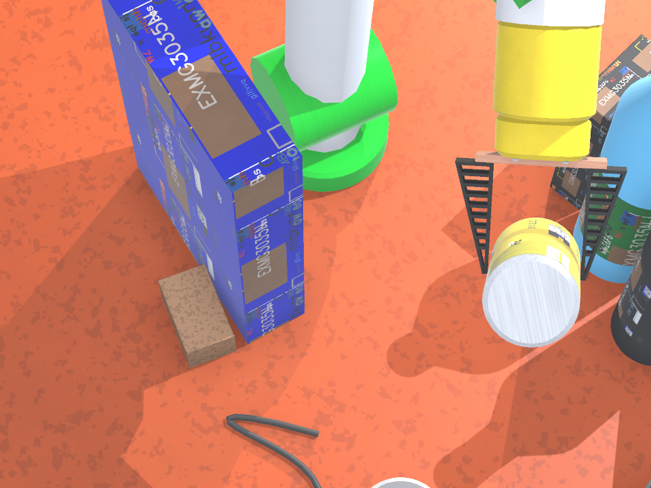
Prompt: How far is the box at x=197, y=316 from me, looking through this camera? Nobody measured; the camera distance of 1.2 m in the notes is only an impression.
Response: It's about 1.394 m away.

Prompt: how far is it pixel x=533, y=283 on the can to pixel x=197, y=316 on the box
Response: roughly 0.438 m

